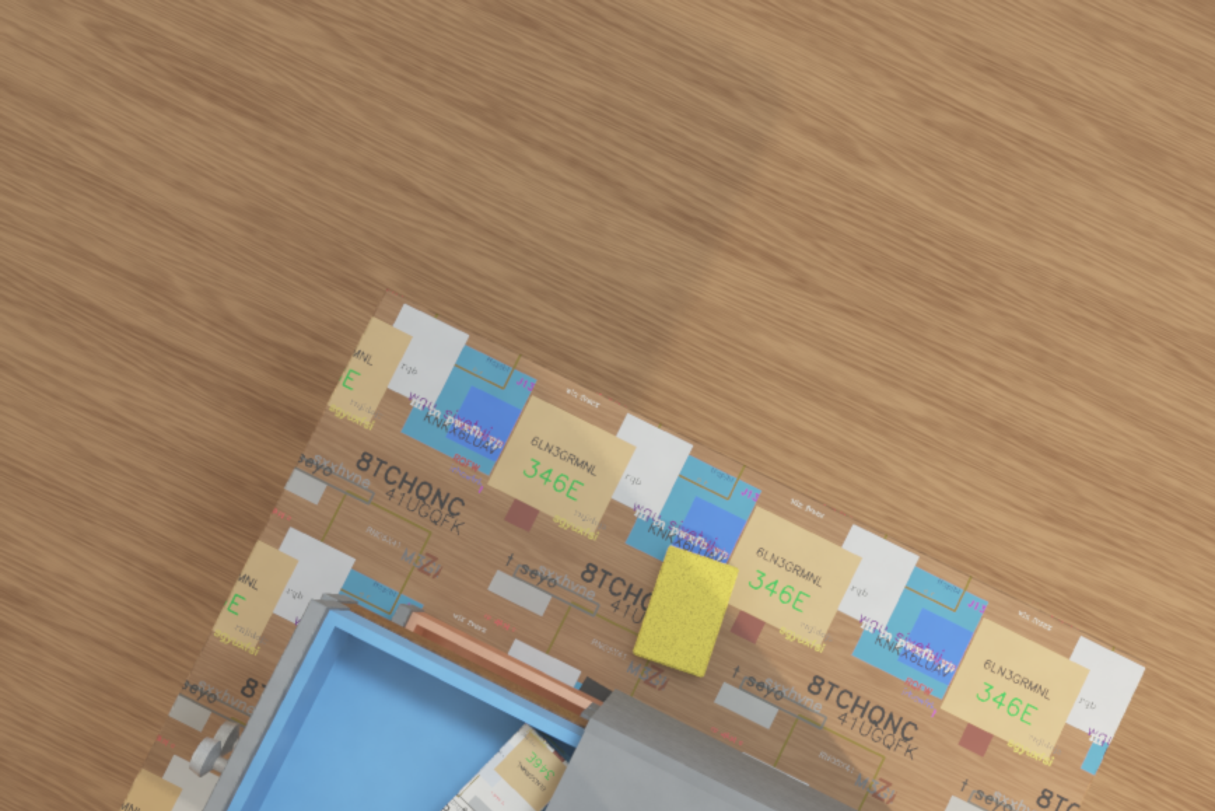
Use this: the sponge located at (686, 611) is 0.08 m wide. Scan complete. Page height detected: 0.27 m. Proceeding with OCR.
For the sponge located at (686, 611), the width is 0.08 m.
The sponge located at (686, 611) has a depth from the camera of 1.81 m.
